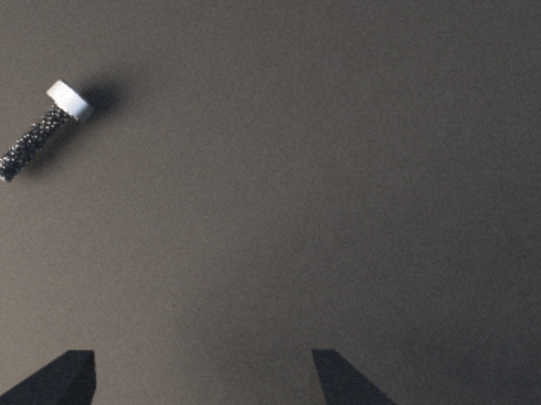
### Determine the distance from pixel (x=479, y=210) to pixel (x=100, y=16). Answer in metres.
Straight line: 0.15m.

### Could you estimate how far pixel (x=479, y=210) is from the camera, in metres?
Estimated at 0.18m.

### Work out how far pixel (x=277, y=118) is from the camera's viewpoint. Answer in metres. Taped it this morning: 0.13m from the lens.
The depth is 0.13m.

